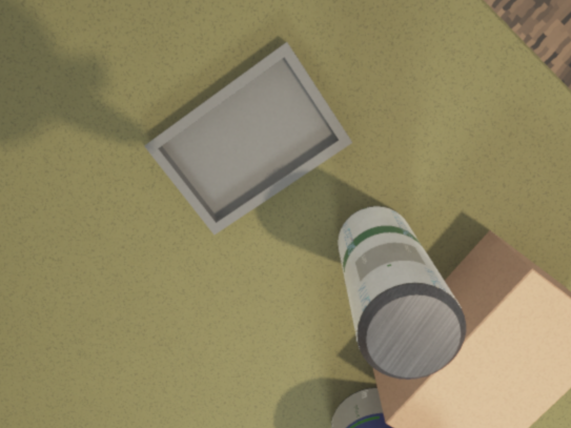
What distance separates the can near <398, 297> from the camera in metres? 0.23 metres
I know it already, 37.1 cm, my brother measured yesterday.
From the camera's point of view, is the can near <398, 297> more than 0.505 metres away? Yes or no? No
